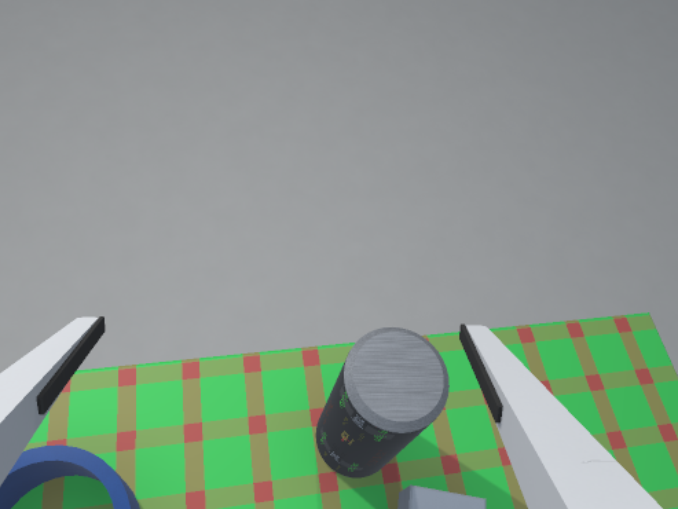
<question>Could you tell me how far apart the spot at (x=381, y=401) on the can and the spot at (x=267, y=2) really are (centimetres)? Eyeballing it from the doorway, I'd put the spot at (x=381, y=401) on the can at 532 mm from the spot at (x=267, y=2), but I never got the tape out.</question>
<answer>163.6</answer>
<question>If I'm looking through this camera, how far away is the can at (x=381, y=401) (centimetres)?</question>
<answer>28.8</answer>
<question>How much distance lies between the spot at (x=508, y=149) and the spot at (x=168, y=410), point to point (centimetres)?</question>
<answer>133</answer>
